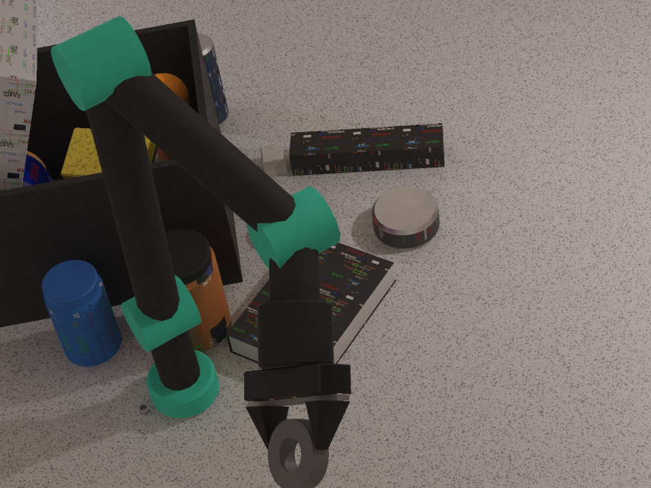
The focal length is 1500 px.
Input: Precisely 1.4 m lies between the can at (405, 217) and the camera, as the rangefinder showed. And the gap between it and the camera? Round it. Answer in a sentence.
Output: The can at (405, 217) sits 1.4 m from the camera.
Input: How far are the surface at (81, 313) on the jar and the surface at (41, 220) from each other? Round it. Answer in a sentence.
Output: Measured in 3D, the distance from the surface at (81, 313) on the jar to the surface at (41, 220) is 0.1 m.
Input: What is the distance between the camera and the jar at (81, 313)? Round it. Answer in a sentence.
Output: Measured from the camera, the jar at (81, 313) is 1.3 m away.
